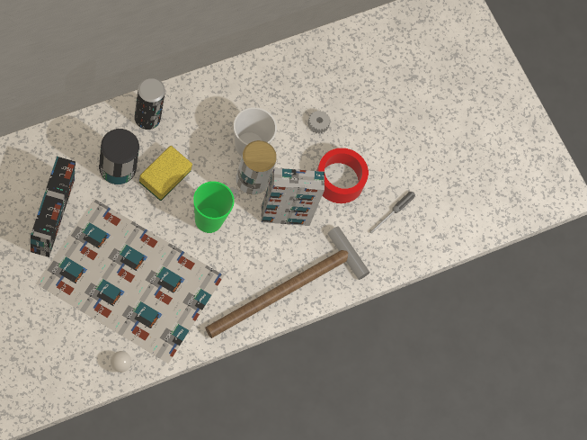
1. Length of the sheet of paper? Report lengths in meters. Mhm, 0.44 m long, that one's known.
0.44
